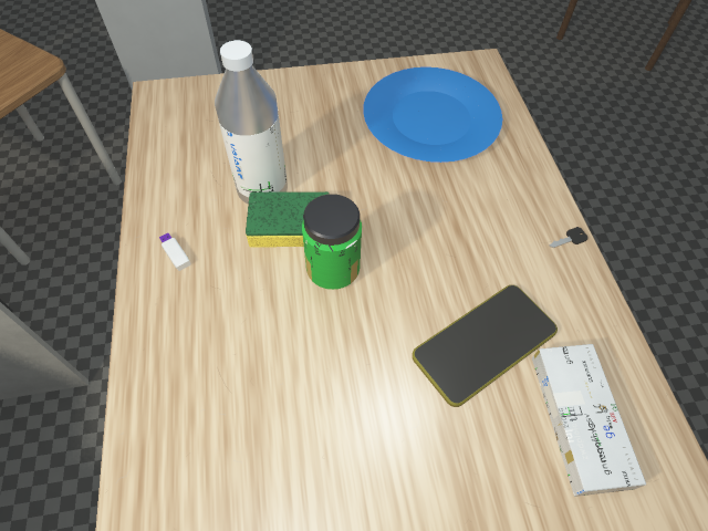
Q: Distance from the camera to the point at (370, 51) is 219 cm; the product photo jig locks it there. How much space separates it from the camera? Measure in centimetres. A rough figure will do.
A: 219 cm
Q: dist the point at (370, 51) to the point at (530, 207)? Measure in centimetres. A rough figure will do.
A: 174 cm
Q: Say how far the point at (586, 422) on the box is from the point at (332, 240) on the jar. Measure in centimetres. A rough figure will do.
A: 29 cm
